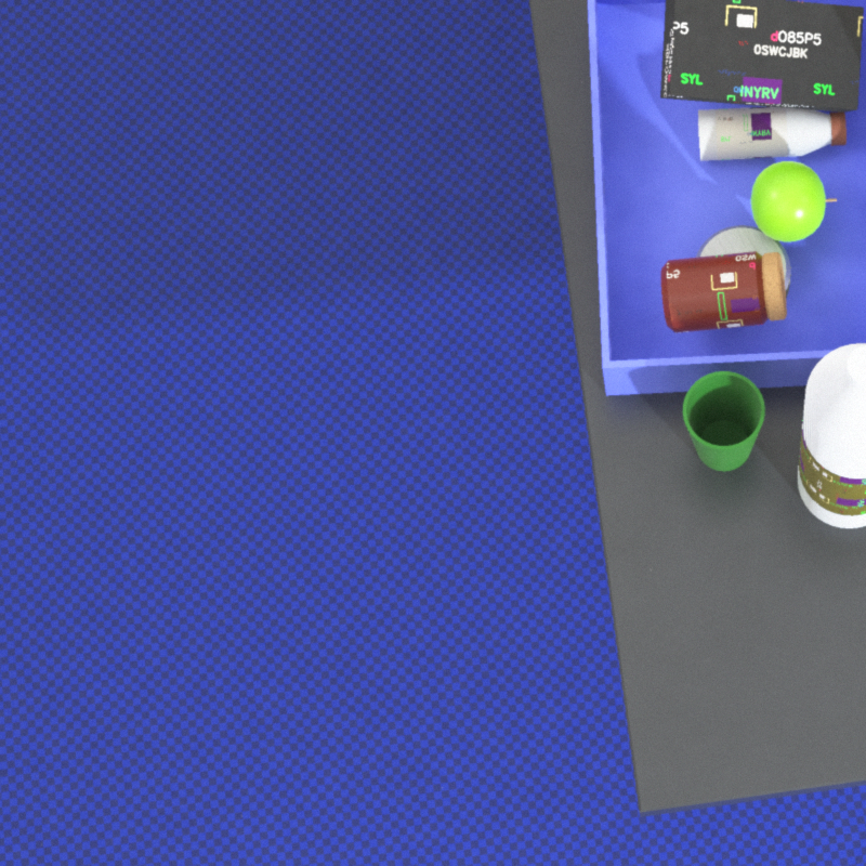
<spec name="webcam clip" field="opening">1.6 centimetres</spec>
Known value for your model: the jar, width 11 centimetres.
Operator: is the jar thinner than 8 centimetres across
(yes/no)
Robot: No
